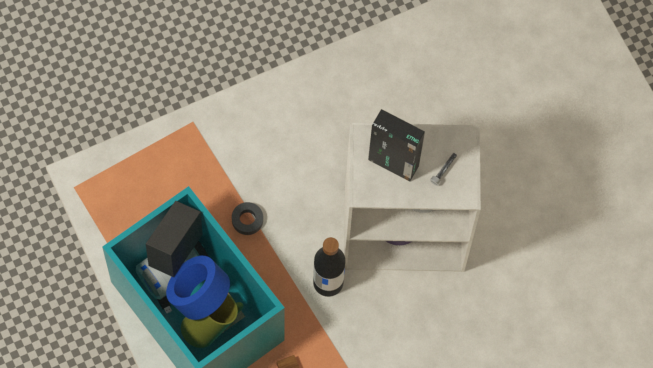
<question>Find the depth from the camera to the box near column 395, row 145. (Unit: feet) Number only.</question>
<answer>12.2</answer>
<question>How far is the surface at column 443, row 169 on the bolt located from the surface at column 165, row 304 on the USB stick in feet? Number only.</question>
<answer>2.1</answer>
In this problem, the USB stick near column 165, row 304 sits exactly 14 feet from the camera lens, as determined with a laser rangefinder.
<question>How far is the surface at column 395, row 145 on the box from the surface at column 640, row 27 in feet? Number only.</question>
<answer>5.1</answer>
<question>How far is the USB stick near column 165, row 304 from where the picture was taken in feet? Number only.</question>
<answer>14</answer>
